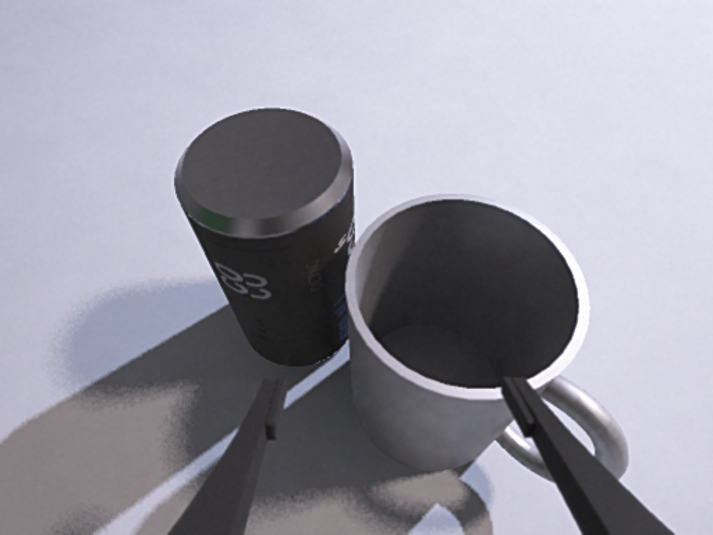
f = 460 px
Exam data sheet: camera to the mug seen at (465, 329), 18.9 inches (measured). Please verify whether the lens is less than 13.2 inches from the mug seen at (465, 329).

No

